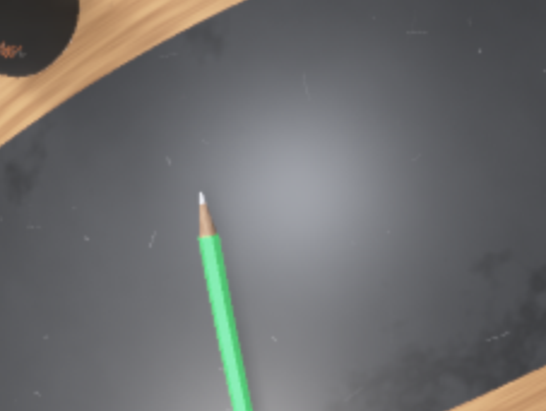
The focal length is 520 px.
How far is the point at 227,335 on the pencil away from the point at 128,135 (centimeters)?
It's about 9.5 cm.

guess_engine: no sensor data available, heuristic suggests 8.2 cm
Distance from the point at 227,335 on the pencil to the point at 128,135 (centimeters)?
~9.5 cm

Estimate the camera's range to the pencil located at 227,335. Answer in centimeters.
Roughly 21.5 cm from the viewpoint.

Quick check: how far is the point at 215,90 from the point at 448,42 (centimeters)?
Around 9.8 cm, point to point.

